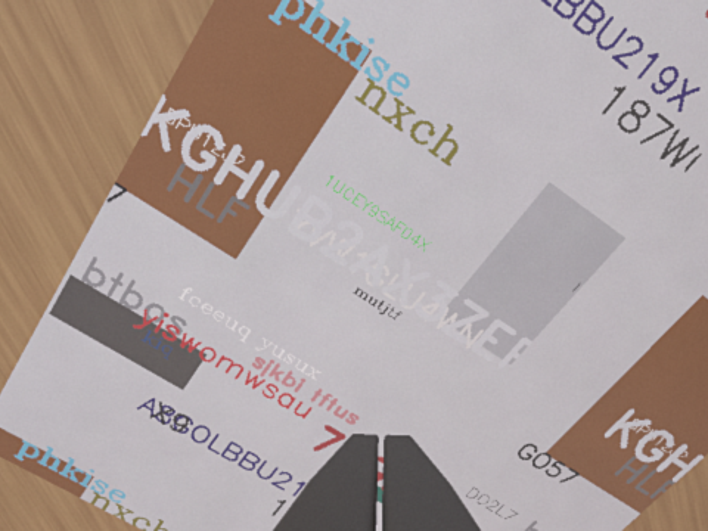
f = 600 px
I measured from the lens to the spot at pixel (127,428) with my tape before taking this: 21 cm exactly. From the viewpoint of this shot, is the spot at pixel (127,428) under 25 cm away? yep
